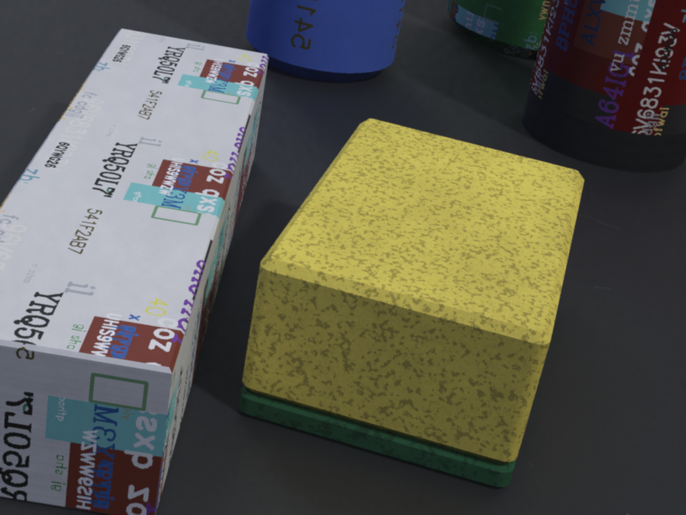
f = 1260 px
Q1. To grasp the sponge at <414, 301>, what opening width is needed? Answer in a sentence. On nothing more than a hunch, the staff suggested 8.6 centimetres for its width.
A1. It's about 6.3 centimetres across.

